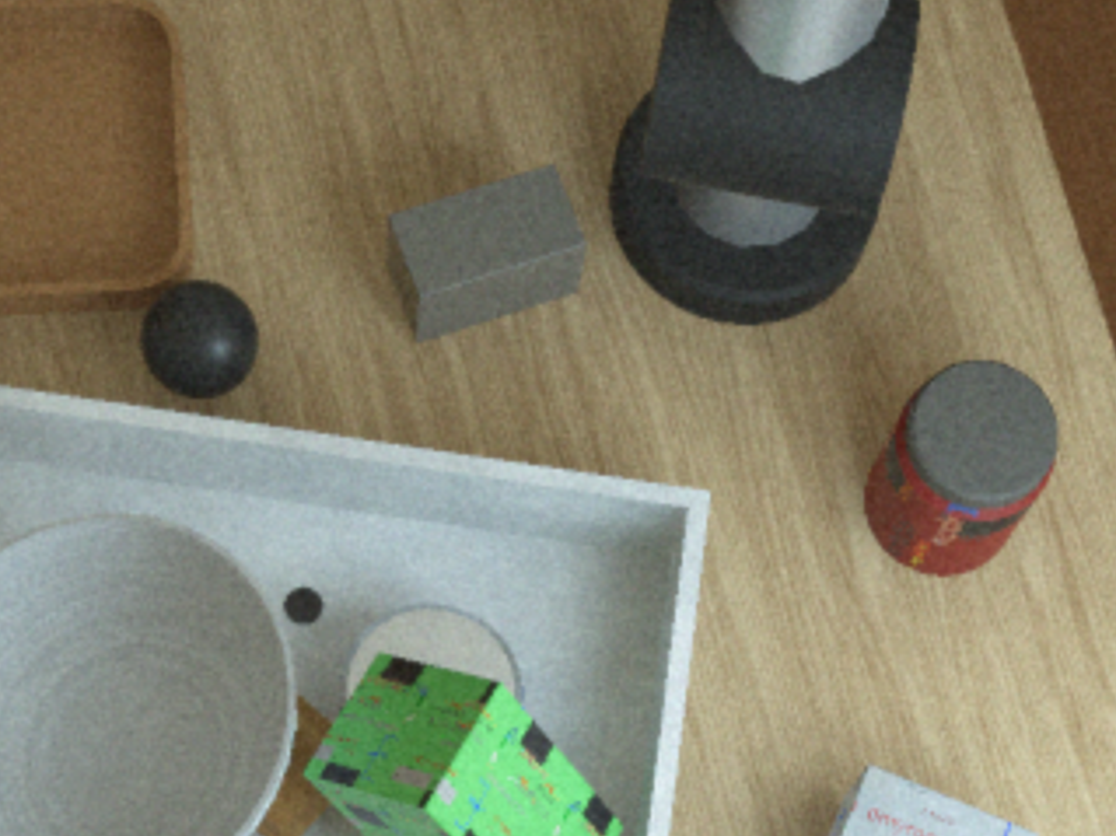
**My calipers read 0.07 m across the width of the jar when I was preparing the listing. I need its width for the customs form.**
It's 0.07 m.

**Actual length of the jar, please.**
0.11 m end to end.

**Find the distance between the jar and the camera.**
The camera is 1.24 m from the jar.

